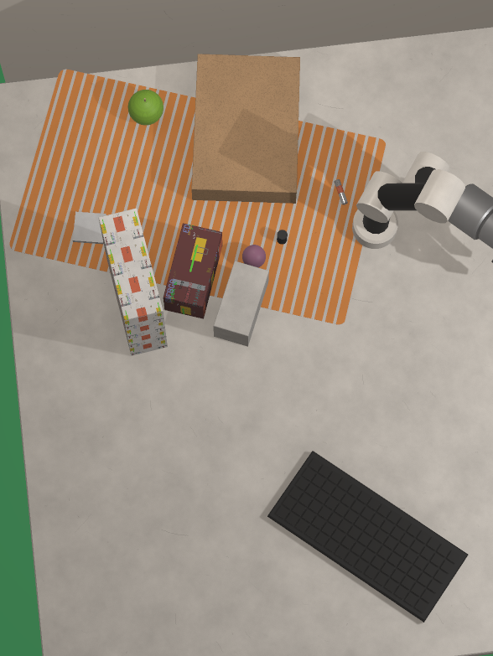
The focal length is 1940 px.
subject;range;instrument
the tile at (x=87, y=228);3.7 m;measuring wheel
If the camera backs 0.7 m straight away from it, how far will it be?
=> 4.4 m
